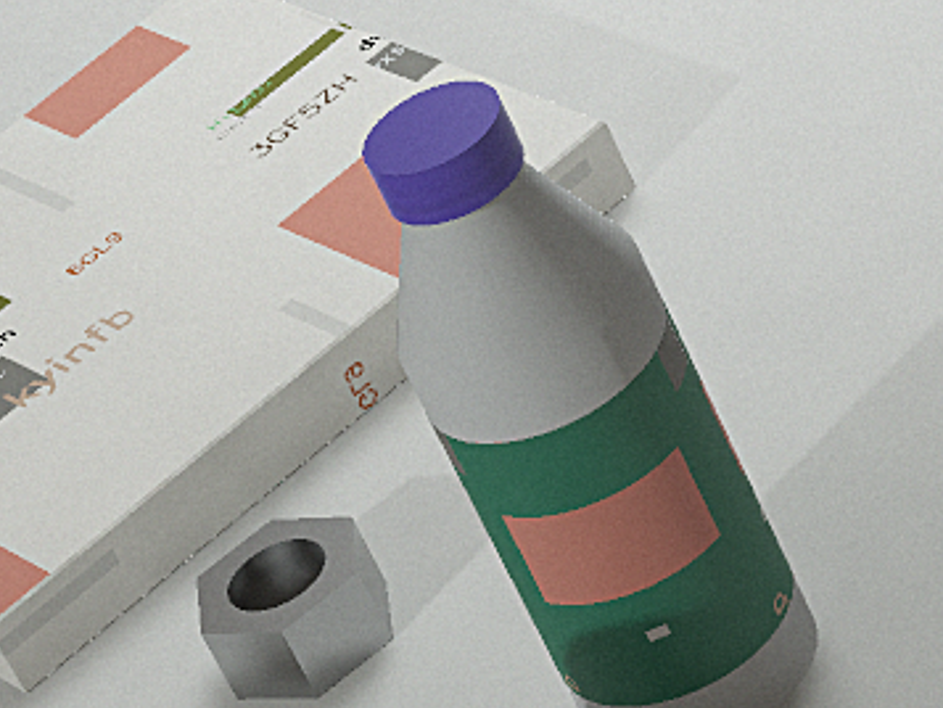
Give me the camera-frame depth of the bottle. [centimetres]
roughly 115.9 centimetres

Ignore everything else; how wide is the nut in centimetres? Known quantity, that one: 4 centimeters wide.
4 centimetres

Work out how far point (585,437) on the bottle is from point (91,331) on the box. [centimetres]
roughly 25.2 centimetres

